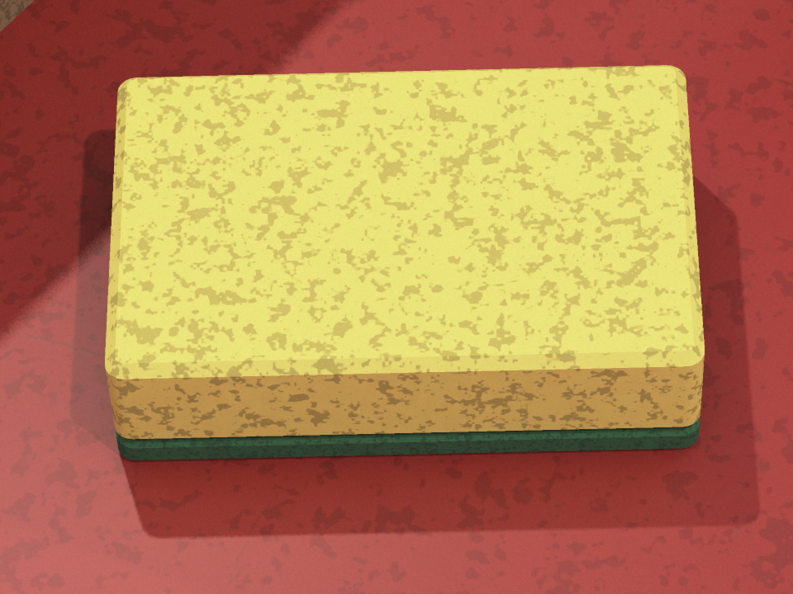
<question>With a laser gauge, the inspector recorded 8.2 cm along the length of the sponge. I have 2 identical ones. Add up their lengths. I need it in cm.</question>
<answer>16.4 cm</answer>
